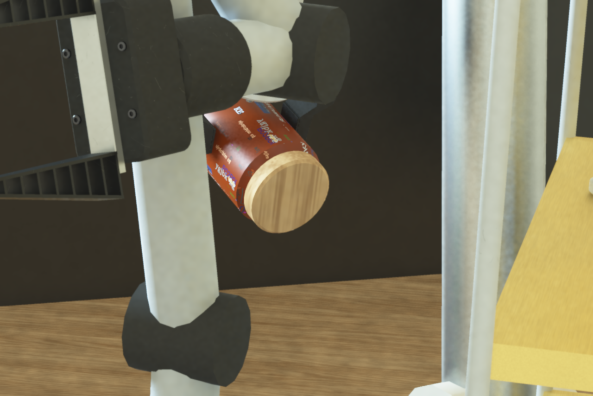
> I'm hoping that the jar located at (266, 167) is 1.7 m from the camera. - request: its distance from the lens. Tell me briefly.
1.378 m, roughly.
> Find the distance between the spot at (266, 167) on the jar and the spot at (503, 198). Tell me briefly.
Just about 0.627 m.
